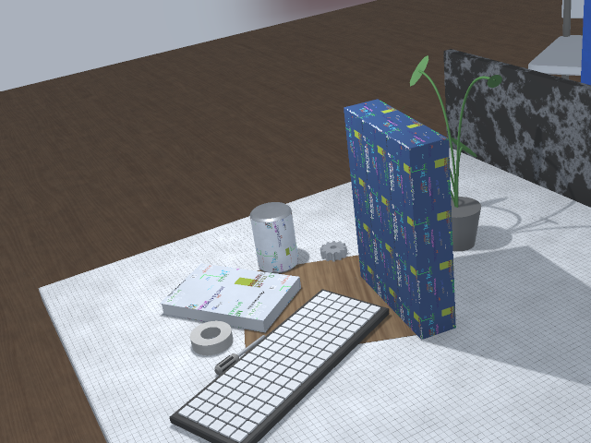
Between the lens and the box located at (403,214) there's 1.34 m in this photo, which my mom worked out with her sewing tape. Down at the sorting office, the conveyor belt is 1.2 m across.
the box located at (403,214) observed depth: 1.34 m
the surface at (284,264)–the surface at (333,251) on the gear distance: 0.115 m
